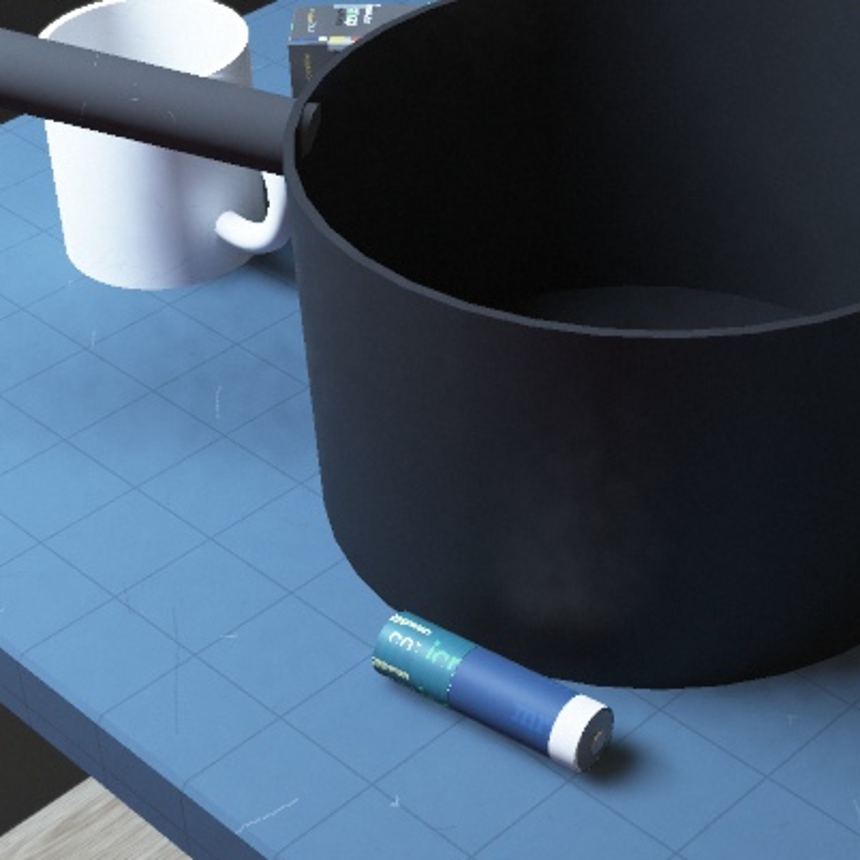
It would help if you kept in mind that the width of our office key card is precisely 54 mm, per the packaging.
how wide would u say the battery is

18 mm

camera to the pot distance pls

695 mm

